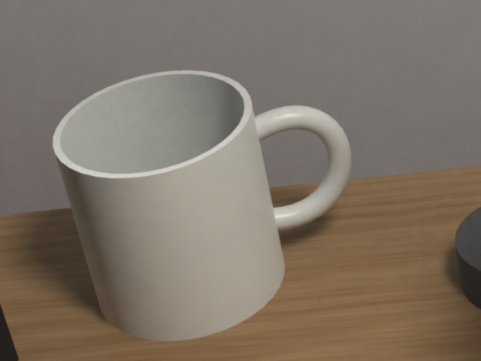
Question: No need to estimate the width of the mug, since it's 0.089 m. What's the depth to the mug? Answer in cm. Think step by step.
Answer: Real size ≈ 8.9 cm (as stated)
Opposite edges: (78, 233), (350, 153)
Apparent size = √((350 - 78)² + (233 - 153)²) = 284 px
Focal length ≈ 1490 px
Distance from the camera = focal length · real size / apparent size = 1490 · 8.9 / 284 = 46.7 cm
